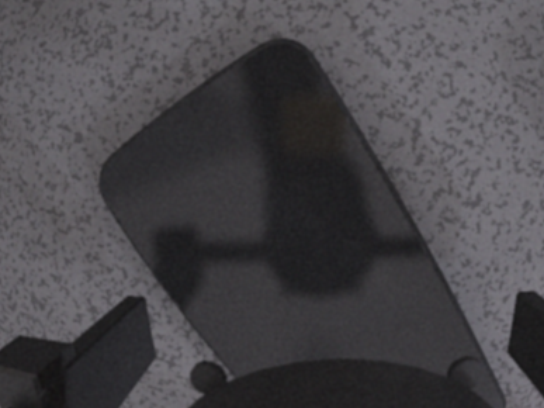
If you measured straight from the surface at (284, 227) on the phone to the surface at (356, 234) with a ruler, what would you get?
2cm.
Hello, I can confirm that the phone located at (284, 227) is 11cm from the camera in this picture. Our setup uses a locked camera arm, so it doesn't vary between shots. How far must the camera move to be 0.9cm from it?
10.1cm.
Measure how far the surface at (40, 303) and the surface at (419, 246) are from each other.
14.1cm.
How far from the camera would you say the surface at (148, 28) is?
11.2cm.
